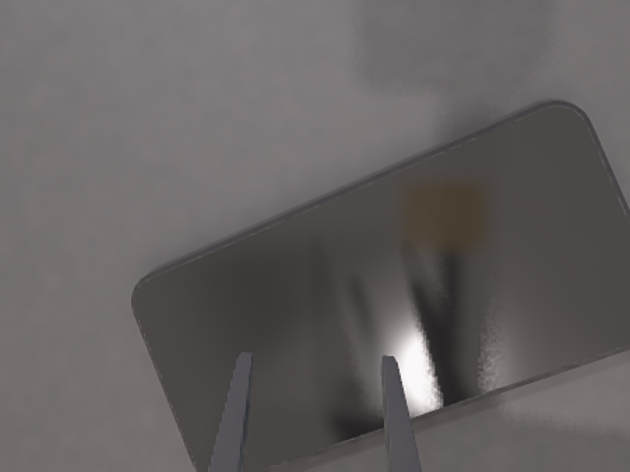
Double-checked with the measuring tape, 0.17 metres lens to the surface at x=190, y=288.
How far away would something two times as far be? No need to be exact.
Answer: 0.34 metres.
